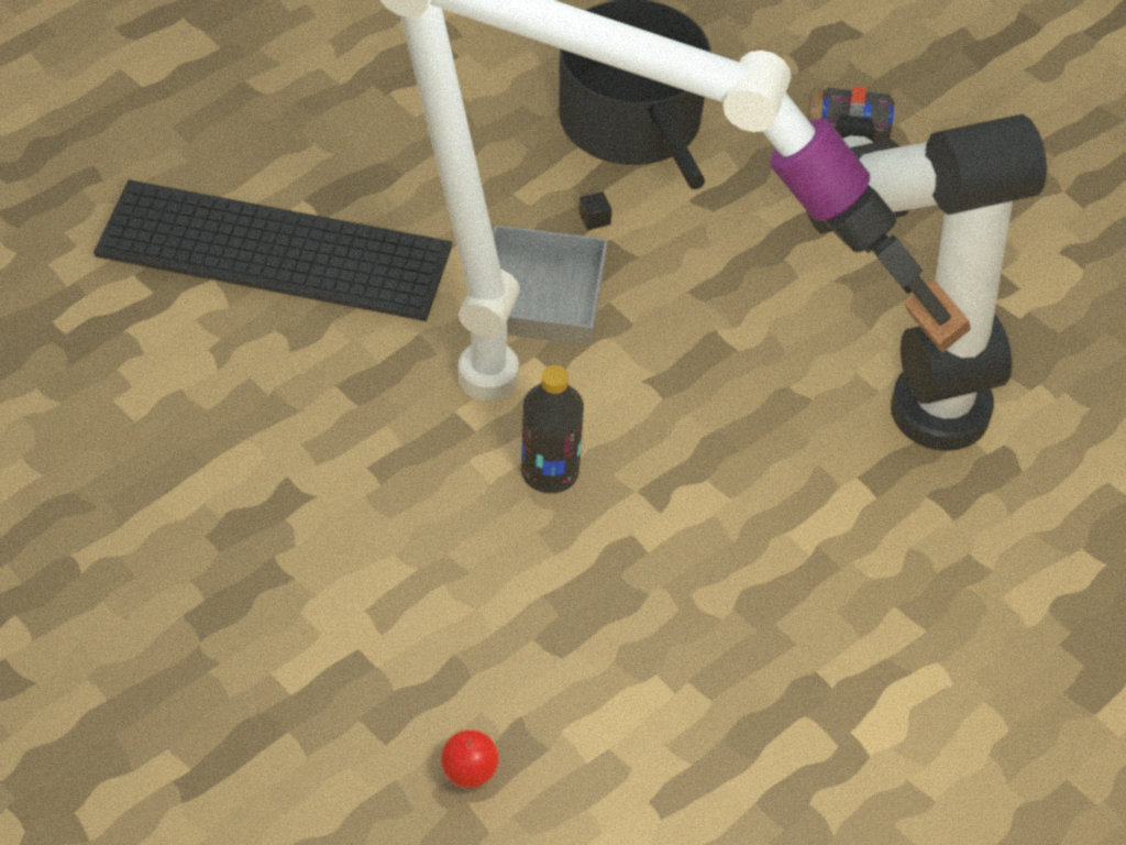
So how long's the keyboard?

43 cm

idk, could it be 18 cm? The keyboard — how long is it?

43 cm

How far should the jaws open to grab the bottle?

7 cm

